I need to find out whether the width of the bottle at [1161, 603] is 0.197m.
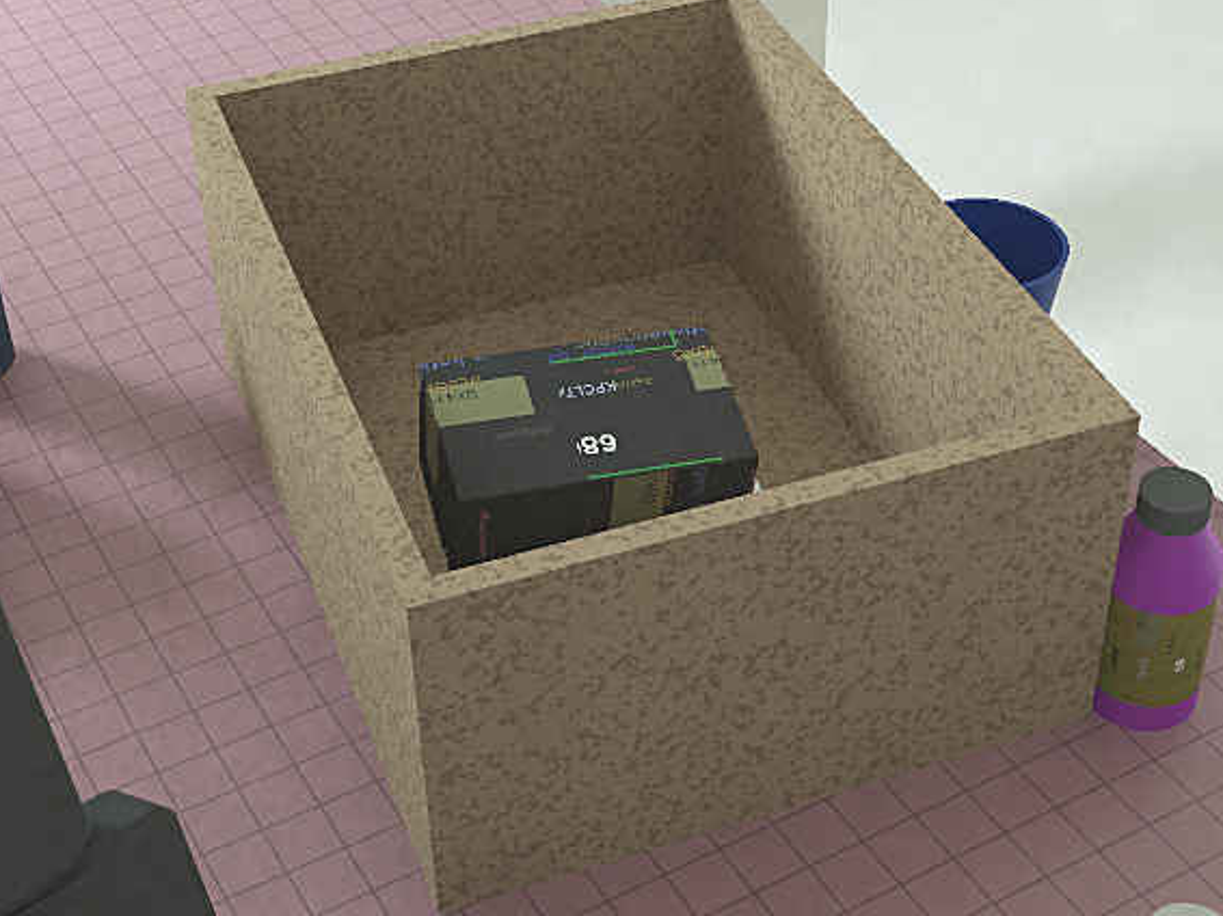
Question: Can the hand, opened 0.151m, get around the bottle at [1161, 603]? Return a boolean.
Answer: true

